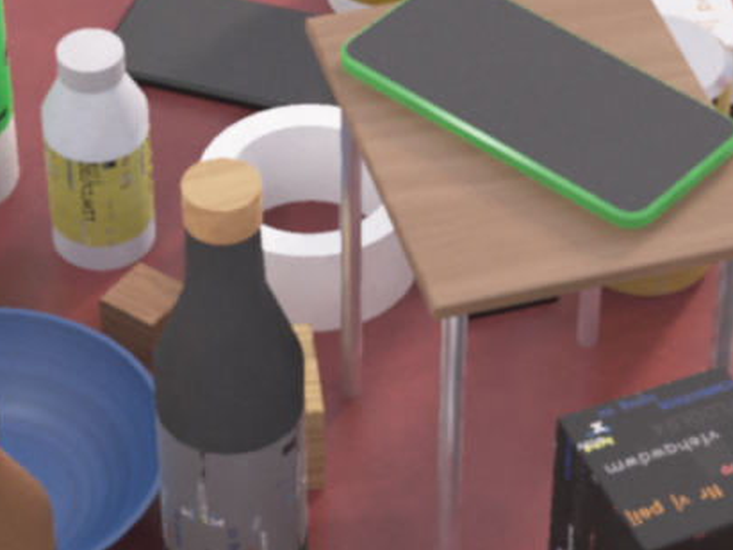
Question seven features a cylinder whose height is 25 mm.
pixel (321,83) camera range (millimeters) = 1557
